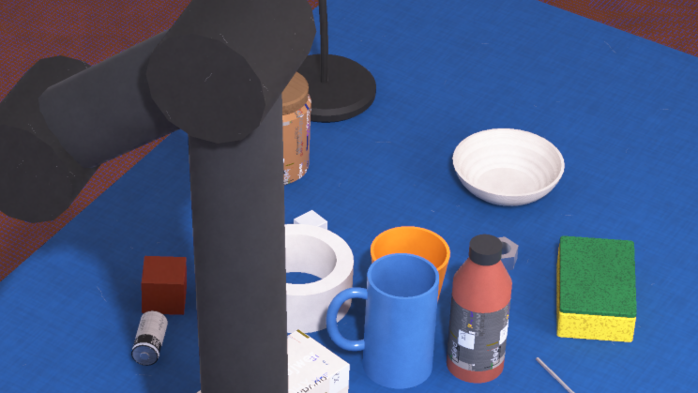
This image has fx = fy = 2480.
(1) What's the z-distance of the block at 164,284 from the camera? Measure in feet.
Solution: around 7.8 ft
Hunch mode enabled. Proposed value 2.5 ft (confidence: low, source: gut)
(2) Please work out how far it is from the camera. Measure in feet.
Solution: around 7.8 ft
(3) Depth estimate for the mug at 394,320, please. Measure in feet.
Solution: around 7.5 ft
